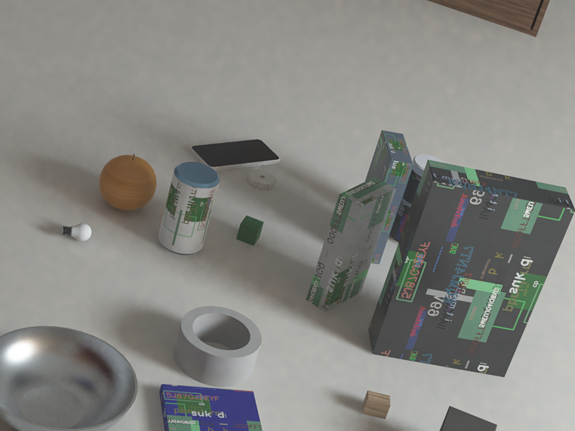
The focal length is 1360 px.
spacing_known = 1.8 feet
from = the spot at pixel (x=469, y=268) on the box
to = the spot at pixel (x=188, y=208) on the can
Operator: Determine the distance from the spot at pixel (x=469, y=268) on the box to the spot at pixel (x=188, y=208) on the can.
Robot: 1.8 feet
